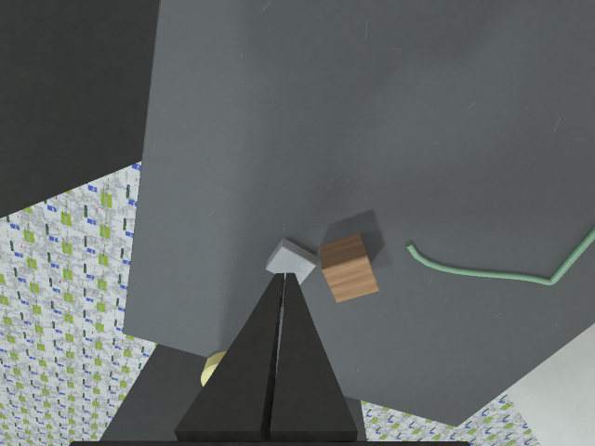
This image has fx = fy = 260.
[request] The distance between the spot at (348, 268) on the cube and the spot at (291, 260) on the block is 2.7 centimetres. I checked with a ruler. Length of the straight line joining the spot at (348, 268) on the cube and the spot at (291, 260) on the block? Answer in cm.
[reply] 2.7 centimetres
